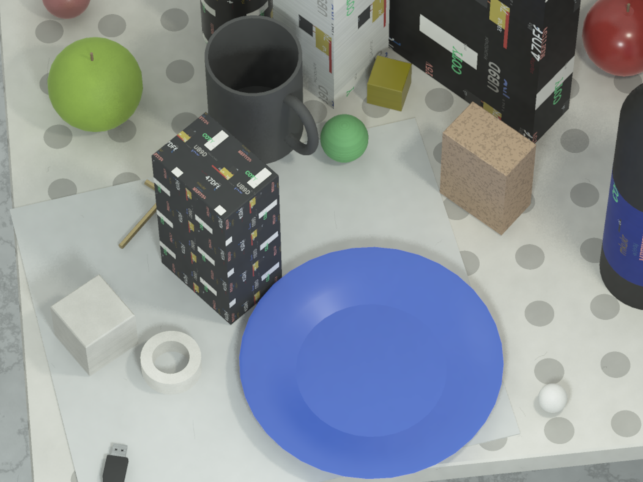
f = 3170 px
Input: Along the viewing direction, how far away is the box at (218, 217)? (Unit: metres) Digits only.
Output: 2.59
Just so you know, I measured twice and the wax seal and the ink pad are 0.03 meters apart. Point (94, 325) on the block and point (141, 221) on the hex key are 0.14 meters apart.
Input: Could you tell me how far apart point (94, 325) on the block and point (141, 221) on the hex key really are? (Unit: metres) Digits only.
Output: 0.14
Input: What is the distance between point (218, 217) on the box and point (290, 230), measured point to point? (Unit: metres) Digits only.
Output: 0.2
